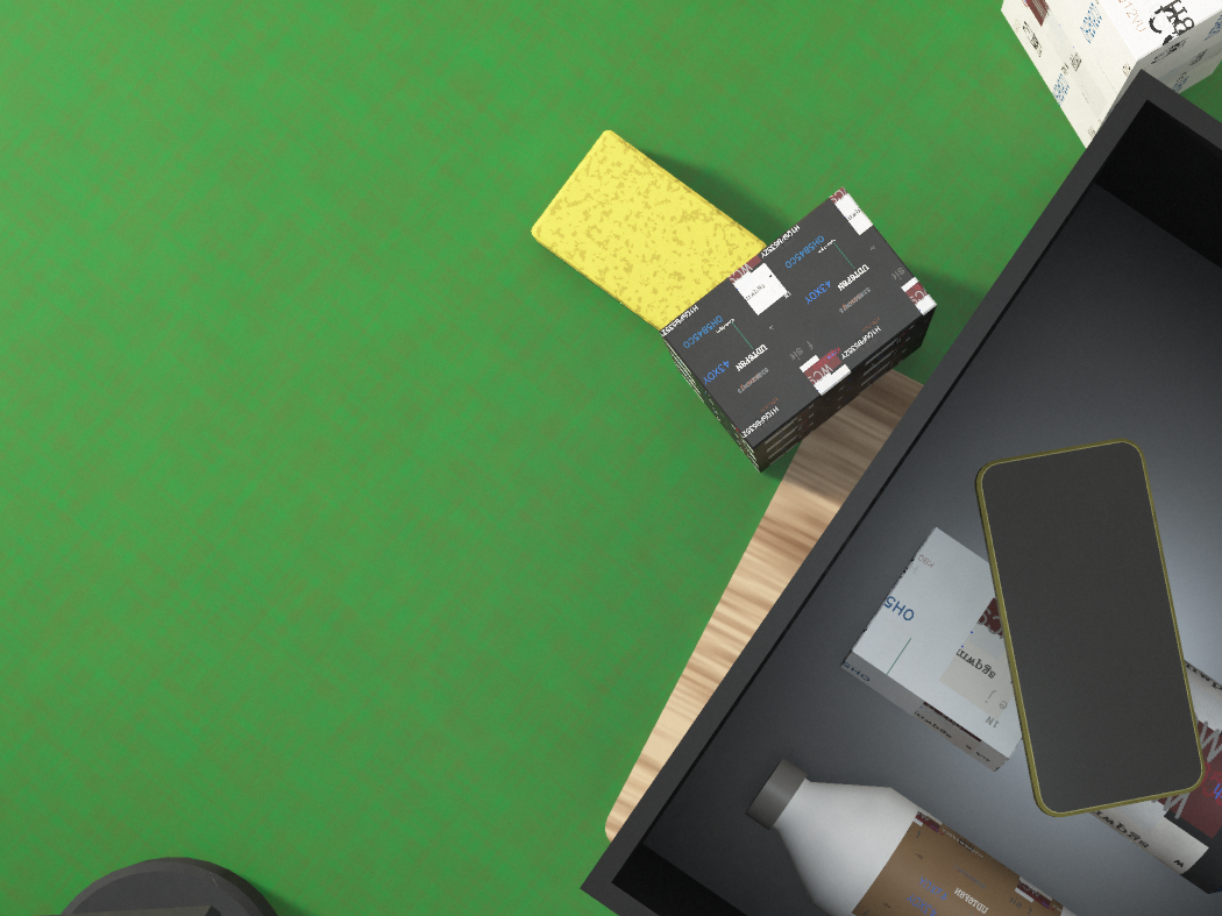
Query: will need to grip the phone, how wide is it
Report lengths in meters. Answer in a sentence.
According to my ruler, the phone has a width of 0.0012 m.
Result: It looks closer to 0.07 m, so I'd double-check that 0.0012 m.
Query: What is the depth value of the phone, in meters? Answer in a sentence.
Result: It's roughly 1.29 m from the lens.
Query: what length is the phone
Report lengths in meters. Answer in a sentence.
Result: I'd say 0.15 m.
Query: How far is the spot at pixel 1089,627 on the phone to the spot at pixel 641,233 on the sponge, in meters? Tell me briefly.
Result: Close to 0.27 m.
